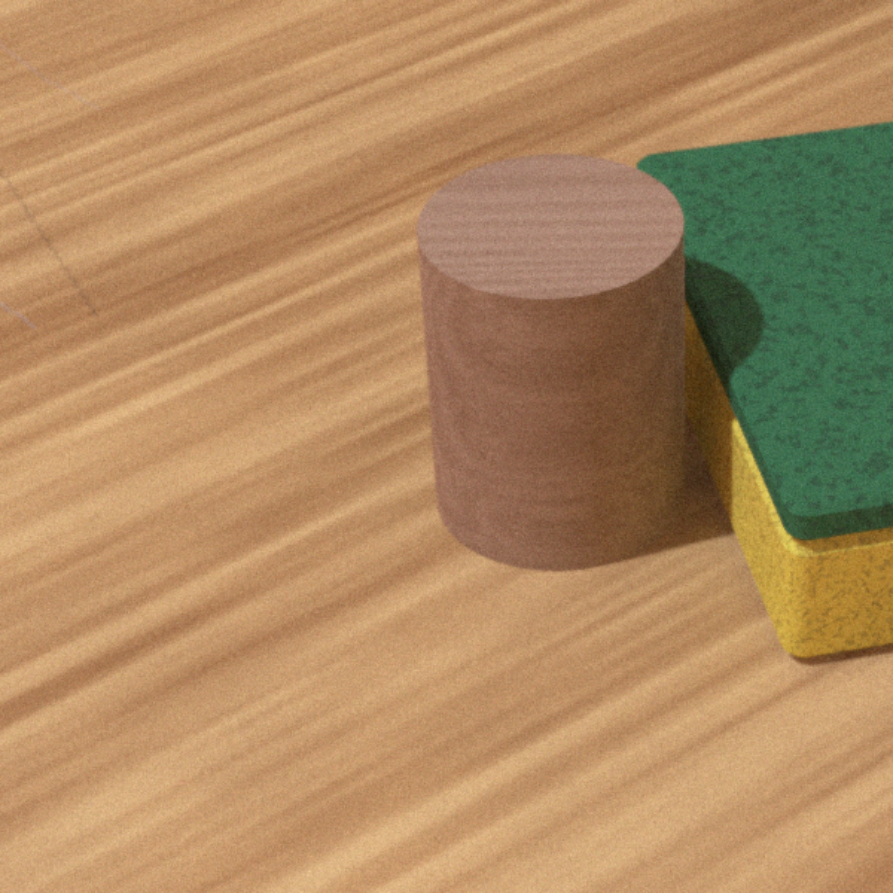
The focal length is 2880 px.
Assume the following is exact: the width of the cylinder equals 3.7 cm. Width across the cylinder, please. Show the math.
True span = 3.7 cm (given)
There's nothing to calculate: the width is 3.7 cm.
